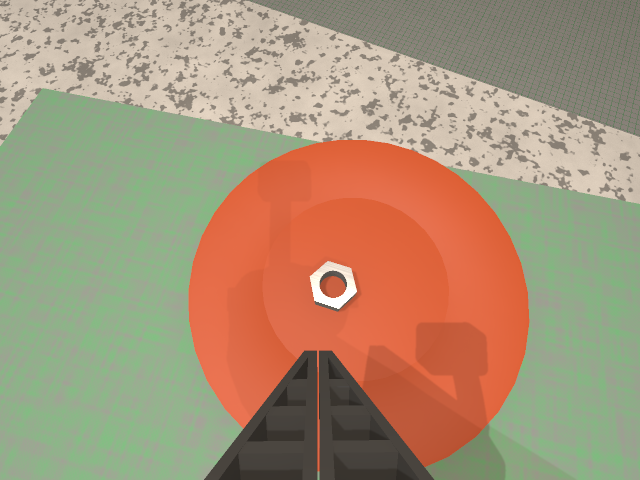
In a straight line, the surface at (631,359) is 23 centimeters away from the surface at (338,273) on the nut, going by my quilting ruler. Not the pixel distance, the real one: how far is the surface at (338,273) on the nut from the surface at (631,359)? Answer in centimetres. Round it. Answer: 23 centimeters.
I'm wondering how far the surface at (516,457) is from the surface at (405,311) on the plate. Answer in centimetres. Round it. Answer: About 12 centimeters.
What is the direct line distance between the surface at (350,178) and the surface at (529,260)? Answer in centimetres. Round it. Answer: About 17 centimeters.
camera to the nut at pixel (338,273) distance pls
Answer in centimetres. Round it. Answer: About 24 centimeters.
